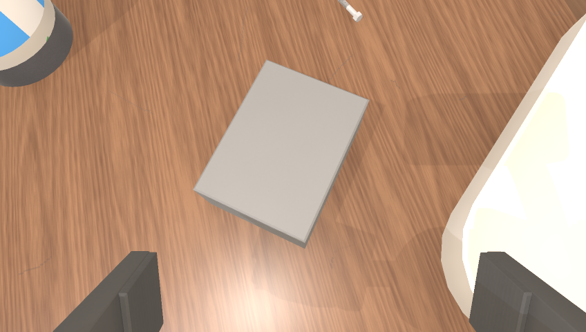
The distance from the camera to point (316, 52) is 19 cm.
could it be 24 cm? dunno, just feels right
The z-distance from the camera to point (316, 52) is 19 cm.
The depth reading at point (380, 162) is 17 cm.
